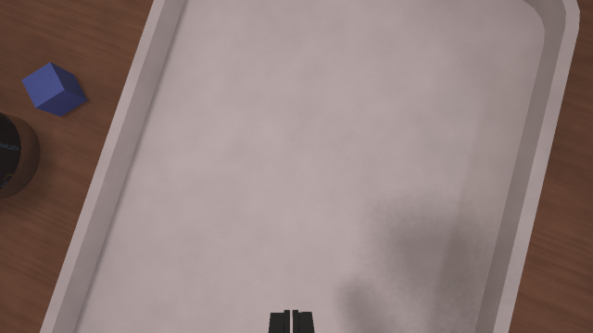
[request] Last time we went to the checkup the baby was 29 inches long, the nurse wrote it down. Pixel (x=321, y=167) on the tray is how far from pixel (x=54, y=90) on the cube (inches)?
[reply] ~6 inches
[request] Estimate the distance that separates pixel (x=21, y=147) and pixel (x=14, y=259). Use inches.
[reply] ~3 inches
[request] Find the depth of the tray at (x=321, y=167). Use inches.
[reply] ~9 inches
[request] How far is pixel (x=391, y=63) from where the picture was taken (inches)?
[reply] ~9 inches
